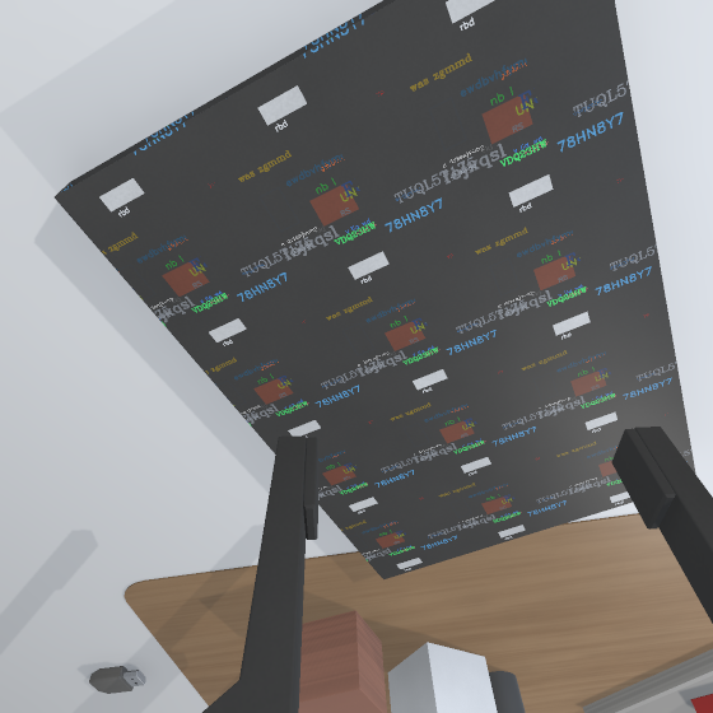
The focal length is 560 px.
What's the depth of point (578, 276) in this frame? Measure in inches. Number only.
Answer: 7.1
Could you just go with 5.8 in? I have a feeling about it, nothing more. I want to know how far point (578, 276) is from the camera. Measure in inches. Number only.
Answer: 7.1
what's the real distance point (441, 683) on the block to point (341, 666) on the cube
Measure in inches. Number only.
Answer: 2.9
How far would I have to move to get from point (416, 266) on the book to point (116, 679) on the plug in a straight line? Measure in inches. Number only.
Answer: 13.1
